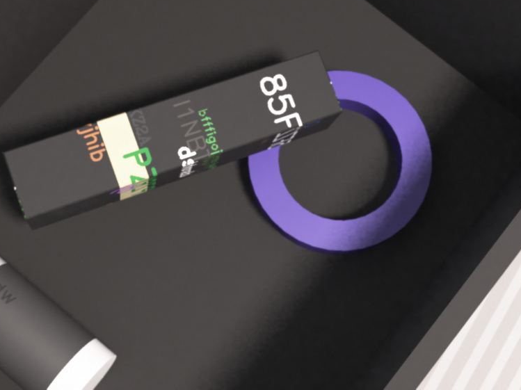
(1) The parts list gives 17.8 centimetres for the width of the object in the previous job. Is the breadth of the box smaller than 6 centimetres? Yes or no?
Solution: yes
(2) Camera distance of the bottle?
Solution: 56.5 centimetres
